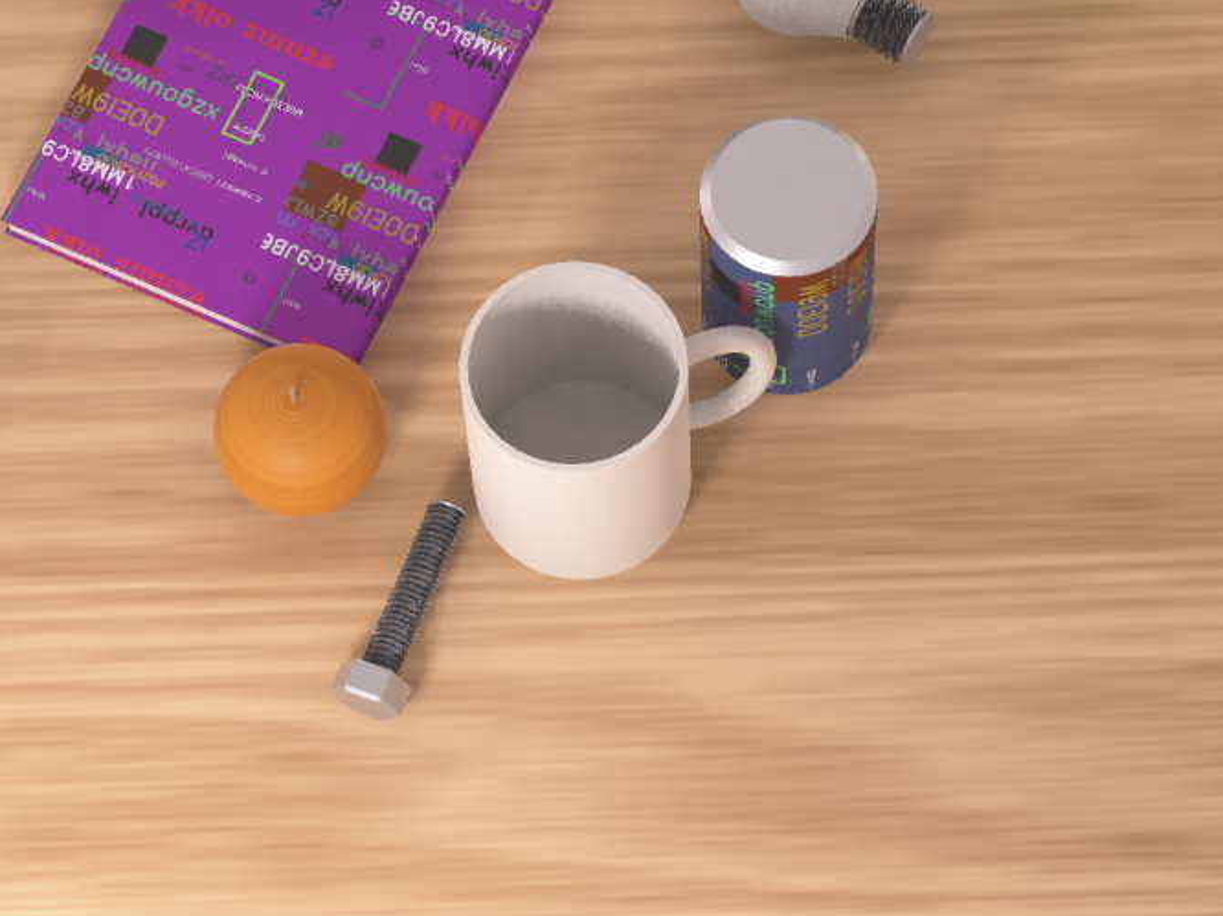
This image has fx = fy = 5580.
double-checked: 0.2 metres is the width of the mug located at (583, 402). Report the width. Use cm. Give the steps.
True span ≈ 20.0 cm (given)
No estimate is needed, so the answer is 20.0 cm.
